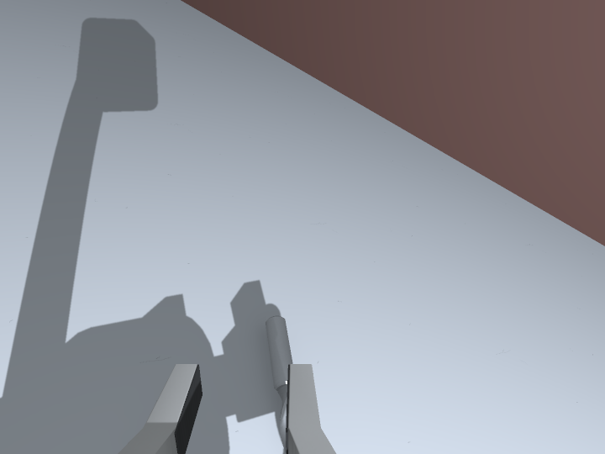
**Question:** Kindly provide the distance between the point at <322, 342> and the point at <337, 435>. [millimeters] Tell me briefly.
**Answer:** Around 51 mm, point to point.

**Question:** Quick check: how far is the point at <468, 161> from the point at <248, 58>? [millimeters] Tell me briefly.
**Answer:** It comes to 355 mm.

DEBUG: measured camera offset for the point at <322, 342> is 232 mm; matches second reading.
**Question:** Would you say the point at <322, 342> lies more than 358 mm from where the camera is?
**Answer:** no

